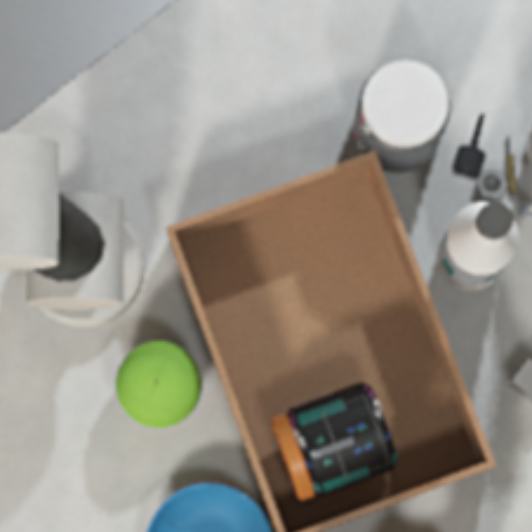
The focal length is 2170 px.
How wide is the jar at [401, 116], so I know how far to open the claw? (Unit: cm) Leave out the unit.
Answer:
8
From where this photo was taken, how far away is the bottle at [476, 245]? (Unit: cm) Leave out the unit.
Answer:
184
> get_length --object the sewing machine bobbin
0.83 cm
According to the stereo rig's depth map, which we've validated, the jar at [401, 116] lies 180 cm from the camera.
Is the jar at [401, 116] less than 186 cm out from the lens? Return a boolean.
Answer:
True
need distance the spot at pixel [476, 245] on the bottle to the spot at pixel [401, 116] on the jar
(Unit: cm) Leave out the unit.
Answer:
13
